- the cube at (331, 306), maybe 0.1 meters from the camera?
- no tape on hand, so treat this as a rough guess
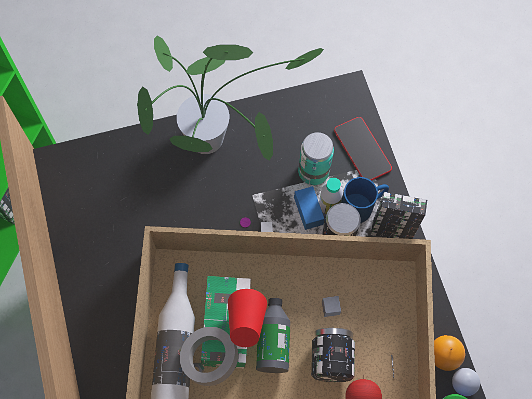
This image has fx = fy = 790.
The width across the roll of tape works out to 0.11 meters.
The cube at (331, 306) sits 1.69 meters from the camera.
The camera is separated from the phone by 1.86 meters.
